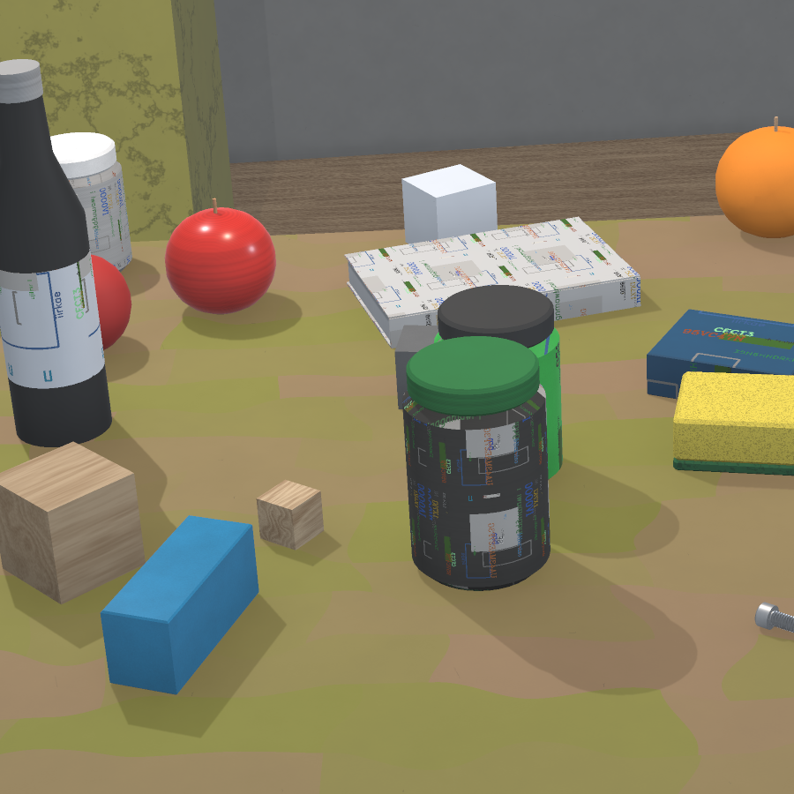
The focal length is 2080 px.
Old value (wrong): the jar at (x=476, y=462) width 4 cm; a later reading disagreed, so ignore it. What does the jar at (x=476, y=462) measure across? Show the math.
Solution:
Depth ≈ 106.2 cm
Edge pixels: (406, 466), (547, 460)
Size in pixels = √((547 - 406)² + (466 - 460)²) = 141 px
Actual size = depth · size in pixels / focal length = 106.2 · 141 / 2080 = 7.2 cm
